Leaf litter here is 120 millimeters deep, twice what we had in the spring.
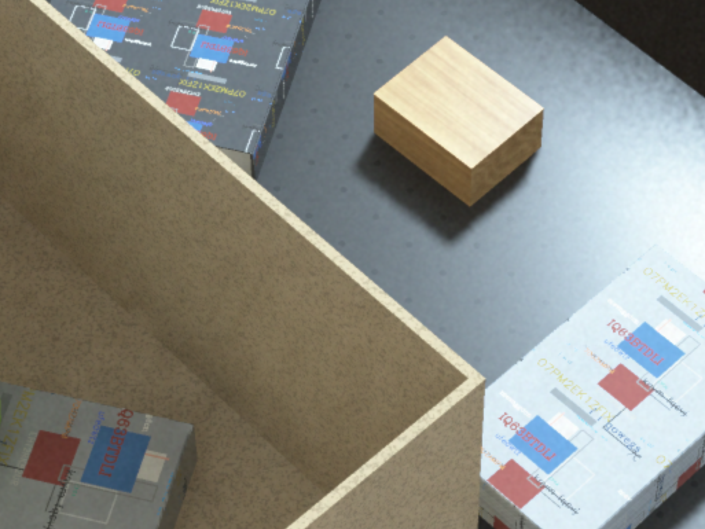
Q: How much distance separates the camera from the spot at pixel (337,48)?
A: 1568 millimeters.
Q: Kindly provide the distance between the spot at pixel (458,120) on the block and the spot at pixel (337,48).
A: 110 millimeters.
